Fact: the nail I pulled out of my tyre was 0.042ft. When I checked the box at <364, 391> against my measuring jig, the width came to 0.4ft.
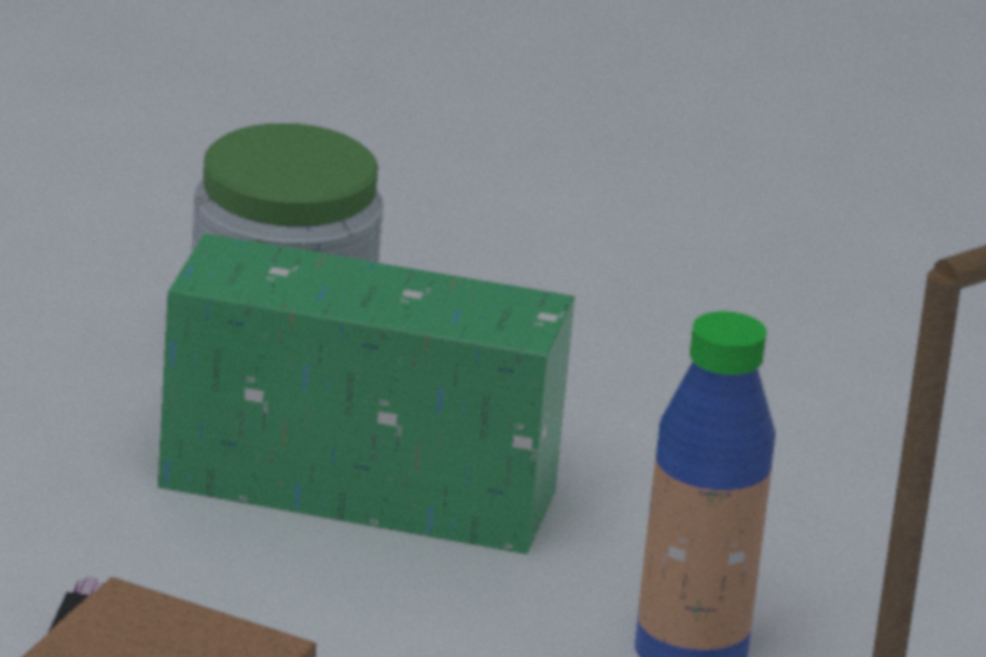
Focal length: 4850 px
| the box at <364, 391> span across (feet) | 0.4 |
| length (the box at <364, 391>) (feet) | 0.6 |
